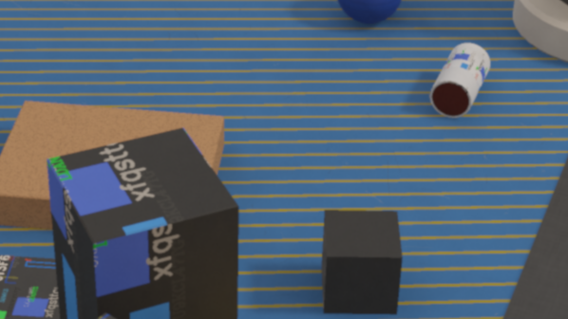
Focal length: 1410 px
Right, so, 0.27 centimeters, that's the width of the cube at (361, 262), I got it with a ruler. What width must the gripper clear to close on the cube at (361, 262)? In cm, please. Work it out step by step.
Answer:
0.27 centimeters can't be right, so I'll go by the picture.
Distance ≈ 87.6 cm
Endpoints: (322, 262), (401, 262)
Size in pixels = 401 - 322 = 79 px
Actual size = distance · size in pixels / focal length = 87.6 · 79 / 1410 = 4.9 cm
